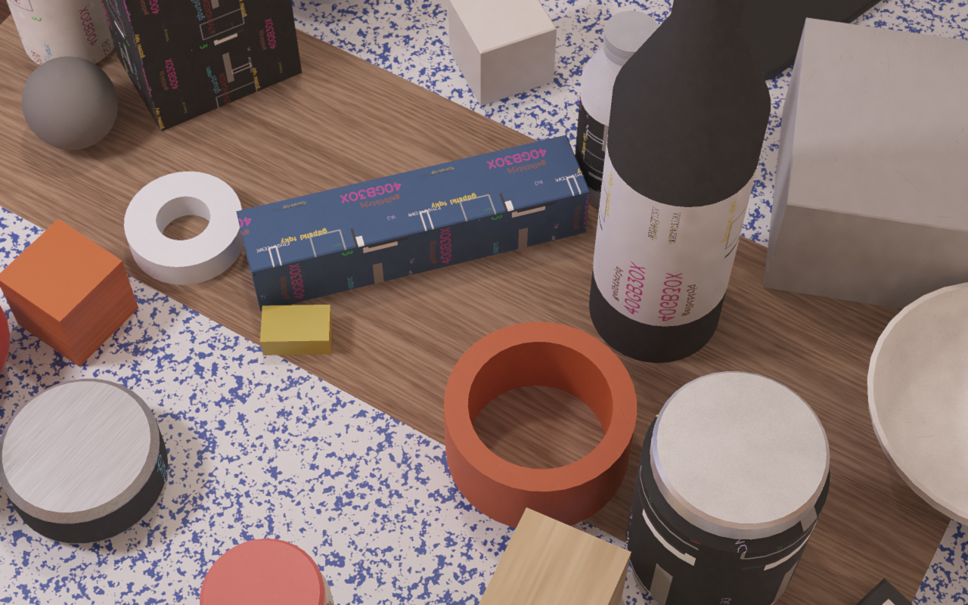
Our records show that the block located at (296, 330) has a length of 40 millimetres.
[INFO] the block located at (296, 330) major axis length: 40 millimetres
